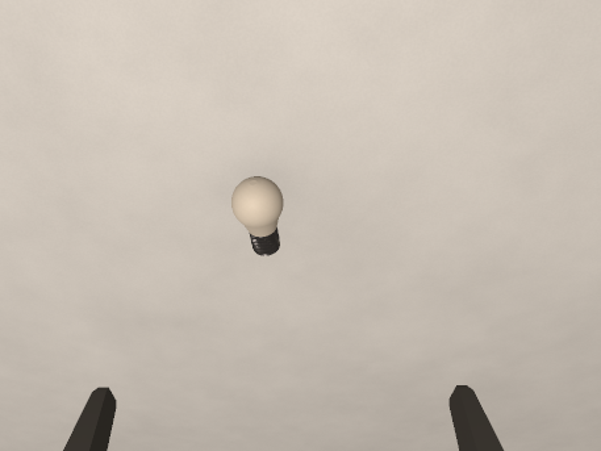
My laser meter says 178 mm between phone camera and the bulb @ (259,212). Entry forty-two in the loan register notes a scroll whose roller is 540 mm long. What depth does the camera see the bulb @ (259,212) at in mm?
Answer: 178
